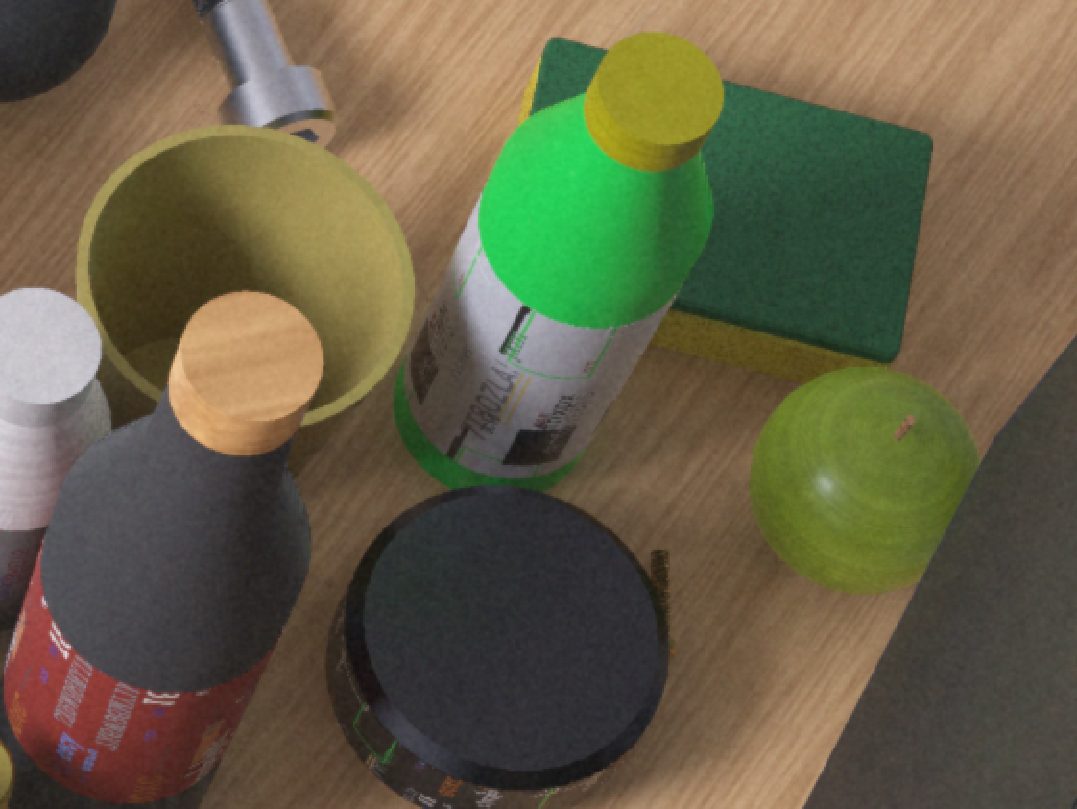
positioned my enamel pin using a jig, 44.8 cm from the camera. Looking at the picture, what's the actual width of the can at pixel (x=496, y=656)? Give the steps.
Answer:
Distance ≈ 105.0 cm
Opposite edges: (349, 582), (644, 730)
Apparent size = √((644 - 349)² + (730 - 582)²) = 330 px
Focal length ≈ 4110 px
Actual size = distance · apparent size / focal length = 105.0 · 330 / 4110 = 8.4 cm
